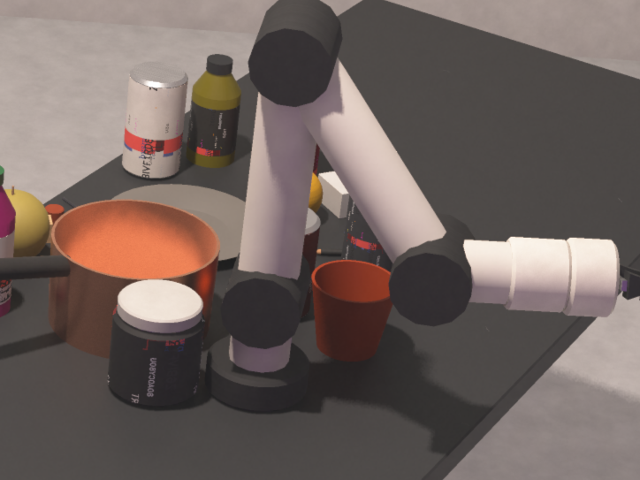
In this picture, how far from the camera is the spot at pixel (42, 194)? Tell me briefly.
Somewhere near 15.4 feet.
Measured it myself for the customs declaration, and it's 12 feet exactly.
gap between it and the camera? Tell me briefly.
12 feet.
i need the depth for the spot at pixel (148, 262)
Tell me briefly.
Depth: 6.7 feet.
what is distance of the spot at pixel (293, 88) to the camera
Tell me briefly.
It's 5.8 feet away.
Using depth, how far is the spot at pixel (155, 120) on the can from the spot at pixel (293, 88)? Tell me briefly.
I get 1.4 feet.
